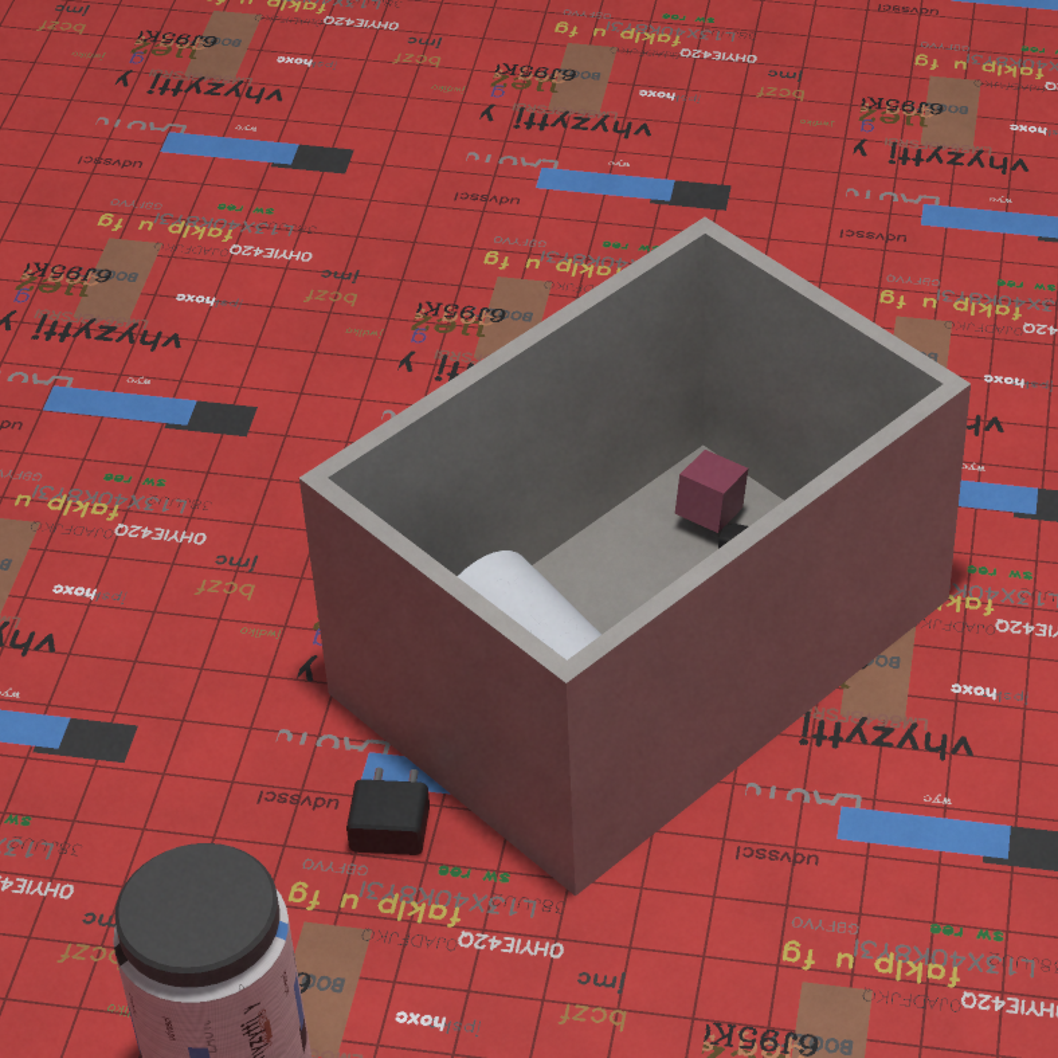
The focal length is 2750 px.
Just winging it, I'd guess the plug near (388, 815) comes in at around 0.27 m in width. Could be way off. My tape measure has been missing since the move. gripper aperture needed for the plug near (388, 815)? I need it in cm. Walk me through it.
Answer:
Depth: about 145.1 cm
Endpoints: (350, 808), (427, 813)
Span in the image = sqrt((427 - 350)^2 + (813 - 808)^2) = 77 px
True span = depth * span in the image / focal length = 145.1 * 77 / 2750 = 4.1 cm
